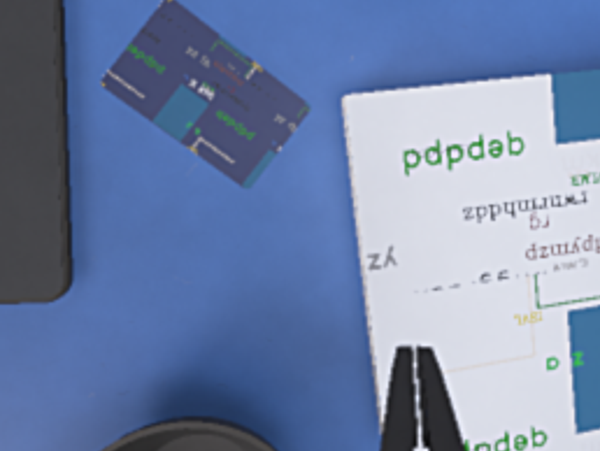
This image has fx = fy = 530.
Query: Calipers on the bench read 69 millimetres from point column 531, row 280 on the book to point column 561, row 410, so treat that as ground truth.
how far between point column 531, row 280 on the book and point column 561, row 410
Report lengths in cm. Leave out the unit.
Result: 6.9
